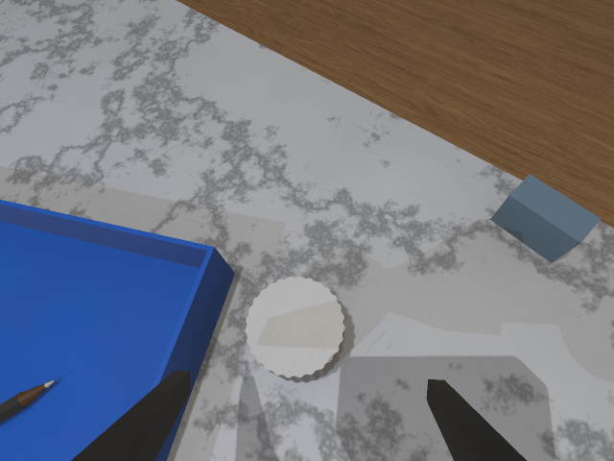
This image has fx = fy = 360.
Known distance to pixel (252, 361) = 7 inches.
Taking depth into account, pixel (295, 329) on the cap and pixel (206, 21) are 11 inches apart.
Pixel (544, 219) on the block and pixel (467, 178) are 2 inches apart.
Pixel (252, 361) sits 7 inches from the camera.
